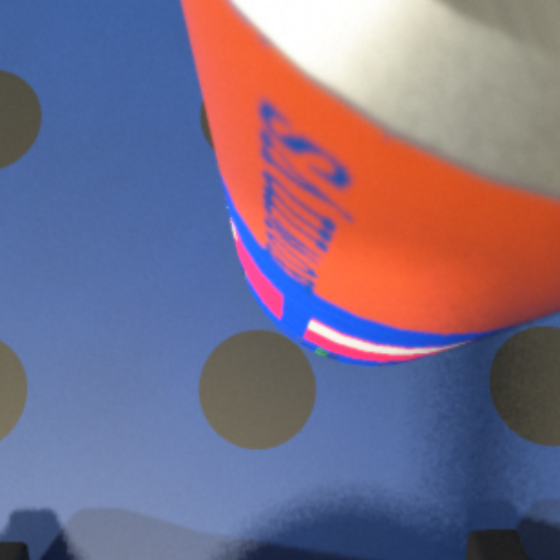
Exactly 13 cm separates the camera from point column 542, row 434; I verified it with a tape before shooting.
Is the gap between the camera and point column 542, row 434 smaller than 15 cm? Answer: Yes.
